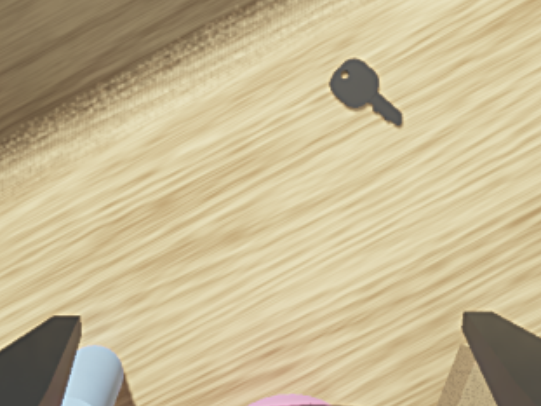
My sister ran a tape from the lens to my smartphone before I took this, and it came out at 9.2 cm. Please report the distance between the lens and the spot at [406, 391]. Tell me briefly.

34.6 cm from the camera.

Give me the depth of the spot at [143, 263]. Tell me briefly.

32.7 cm.

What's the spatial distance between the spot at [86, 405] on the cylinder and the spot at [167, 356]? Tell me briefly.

Just about 6.1 cm.

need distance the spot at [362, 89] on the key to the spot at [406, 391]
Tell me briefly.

About 15.3 cm apart.

